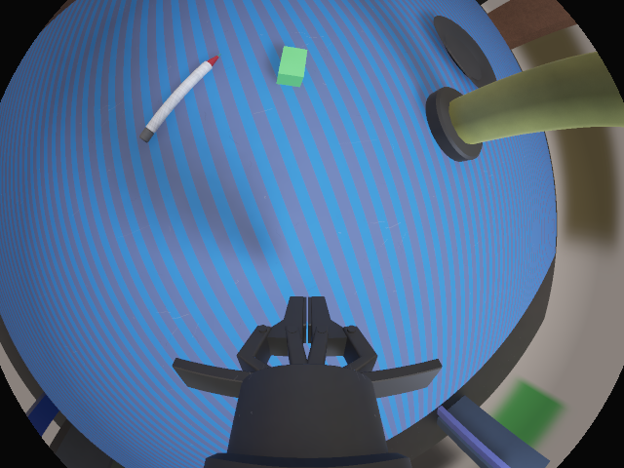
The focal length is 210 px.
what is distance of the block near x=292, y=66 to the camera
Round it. 13 centimetres
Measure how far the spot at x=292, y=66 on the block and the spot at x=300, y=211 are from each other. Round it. 12 centimetres
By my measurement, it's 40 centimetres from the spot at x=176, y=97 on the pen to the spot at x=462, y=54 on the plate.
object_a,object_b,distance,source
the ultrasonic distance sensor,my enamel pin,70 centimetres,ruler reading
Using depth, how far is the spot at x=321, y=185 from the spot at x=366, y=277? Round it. 9 centimetres
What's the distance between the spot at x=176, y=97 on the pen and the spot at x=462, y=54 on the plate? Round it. 40 centimetres
